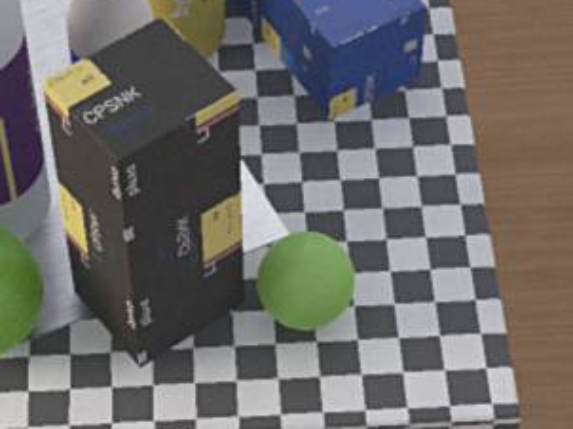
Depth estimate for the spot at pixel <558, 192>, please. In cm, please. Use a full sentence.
The depth of the spot at pixel <558, 192> is 221 centimetres.
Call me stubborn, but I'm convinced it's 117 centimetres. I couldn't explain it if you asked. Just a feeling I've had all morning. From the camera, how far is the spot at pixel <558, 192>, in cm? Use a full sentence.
The scene depth at the spot at pixel <558, 192> is 221 centimetres.
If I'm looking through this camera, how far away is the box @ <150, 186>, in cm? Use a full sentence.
The box @ <150, 186> has a depth from the camera of 94 centimetres.
